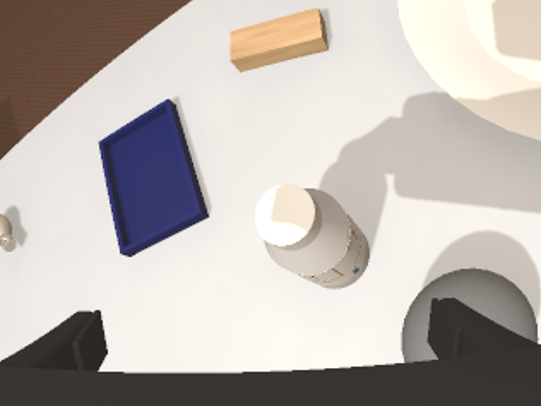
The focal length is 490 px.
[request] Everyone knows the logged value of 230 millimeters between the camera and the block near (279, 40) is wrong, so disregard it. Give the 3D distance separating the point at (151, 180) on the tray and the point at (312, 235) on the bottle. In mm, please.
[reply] 200 millimeters
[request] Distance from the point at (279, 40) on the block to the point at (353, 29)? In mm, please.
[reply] 58 millimeters
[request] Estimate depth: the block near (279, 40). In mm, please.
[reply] 362 millimeters
